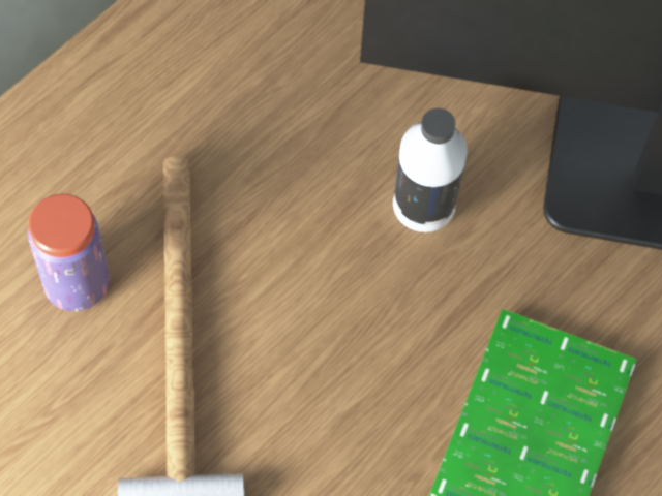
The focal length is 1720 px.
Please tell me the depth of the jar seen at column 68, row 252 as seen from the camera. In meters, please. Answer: 1.49m, roughly.
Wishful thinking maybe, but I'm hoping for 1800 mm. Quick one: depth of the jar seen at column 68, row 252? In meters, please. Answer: 1.49m from the camera.
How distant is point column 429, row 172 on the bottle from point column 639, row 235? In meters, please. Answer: I get 0.24m.
